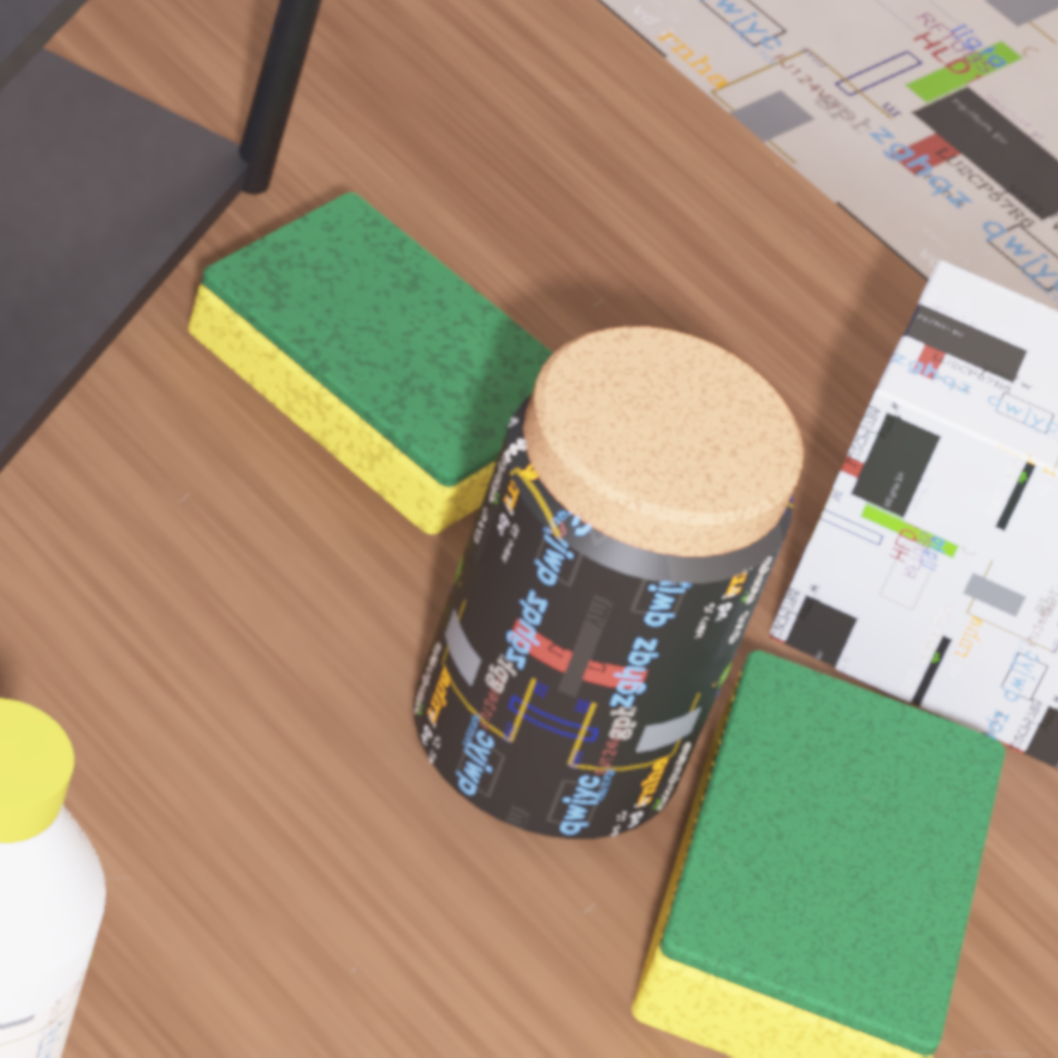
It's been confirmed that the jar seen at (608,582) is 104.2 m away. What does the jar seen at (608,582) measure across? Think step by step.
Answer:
104.2 m can't be right, so I'll go by the picture.
Depth ≈ 104.2 cm
Edge pixels: (471, 529), (742, 637)
Apparent span = √((742 - 471)² + (637 - 529)²) = 292 px
Focal length ≈ 4100 px
Real span = depth · apparent span / focal length = 104.2 · 292 / 4100 = 7.4 cm
